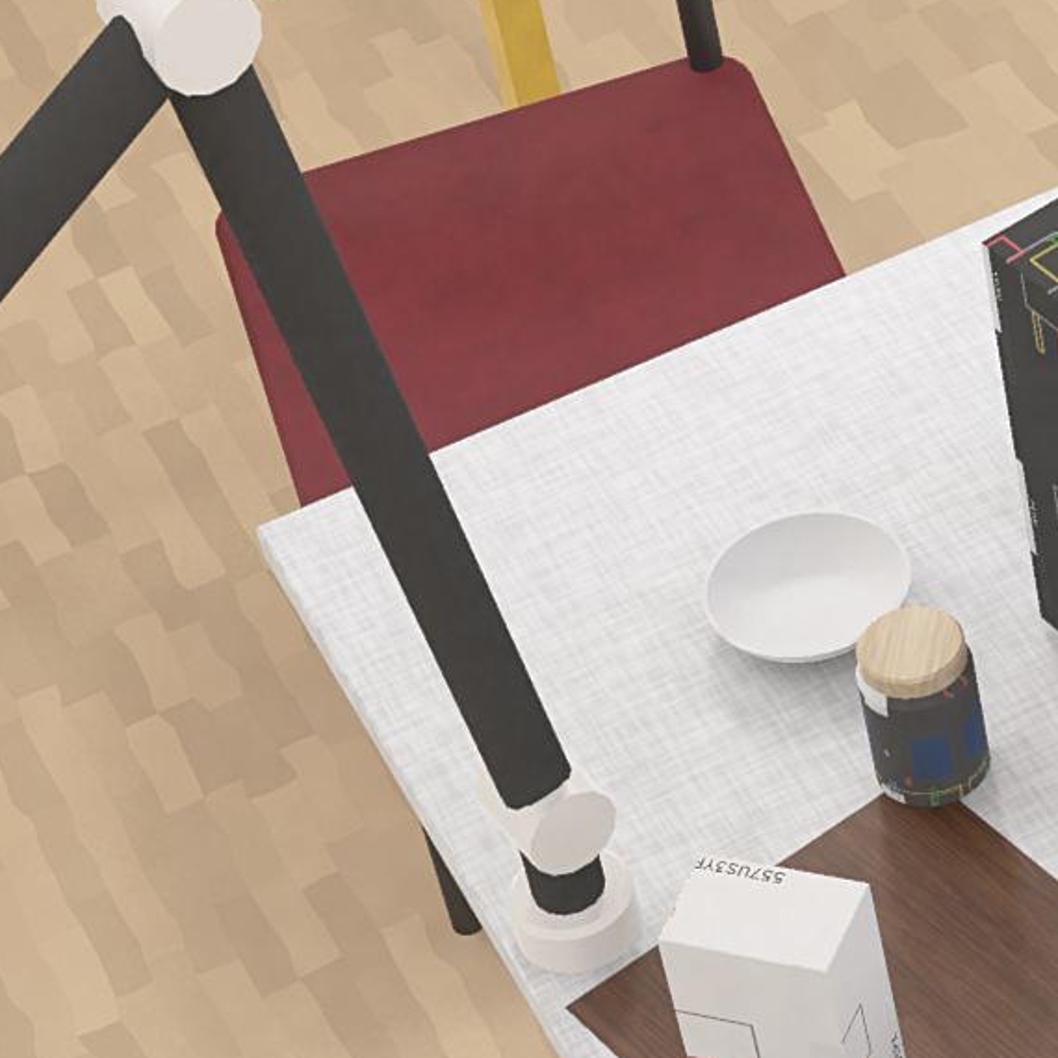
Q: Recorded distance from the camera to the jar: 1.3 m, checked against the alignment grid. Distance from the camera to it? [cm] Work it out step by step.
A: Distance ≈ 130.0 cm (your figure)
Answer: 130.0 cm
